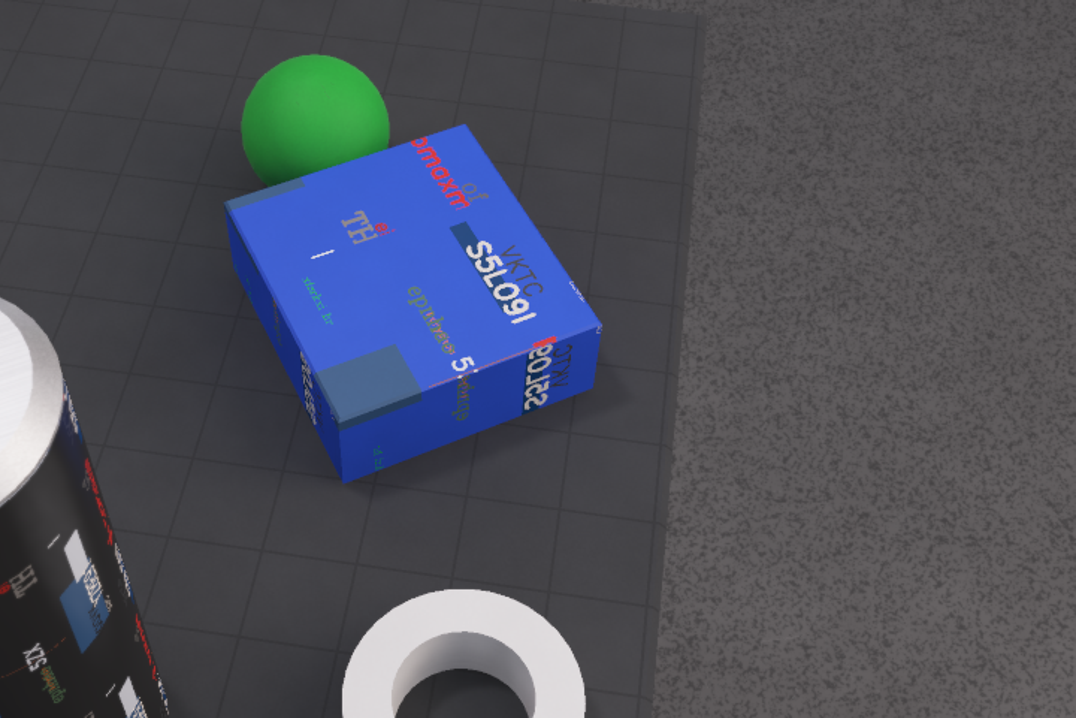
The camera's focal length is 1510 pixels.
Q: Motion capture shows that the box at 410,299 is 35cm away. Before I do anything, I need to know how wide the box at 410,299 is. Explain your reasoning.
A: Depth ≈ 35.0 cm (given)
Endpoints: (274, 346), (544, 242)
Apparent span = √((544 - 274)² + (346 - 242)²) = 289 px
True span = depth × apparent span / focal length = 35.0 × 289 / 1510 = 6.7 cm
